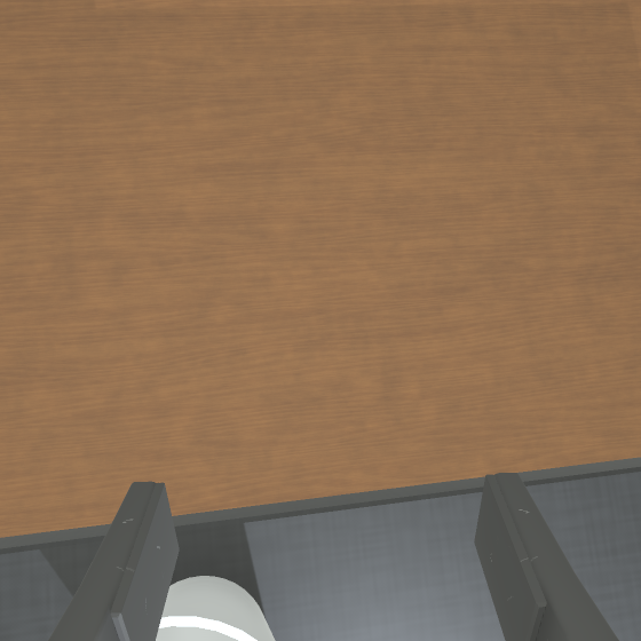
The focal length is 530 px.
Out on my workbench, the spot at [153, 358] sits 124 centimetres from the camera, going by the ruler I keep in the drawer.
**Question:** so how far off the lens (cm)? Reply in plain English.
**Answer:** 124 cm from the camera.

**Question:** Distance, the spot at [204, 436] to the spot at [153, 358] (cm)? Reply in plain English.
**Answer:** 21.8 cm

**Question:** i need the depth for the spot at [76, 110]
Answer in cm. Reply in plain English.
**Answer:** Depth: 130.6 cm.

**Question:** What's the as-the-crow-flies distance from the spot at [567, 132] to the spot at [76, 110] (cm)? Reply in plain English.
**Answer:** 129.5 cm

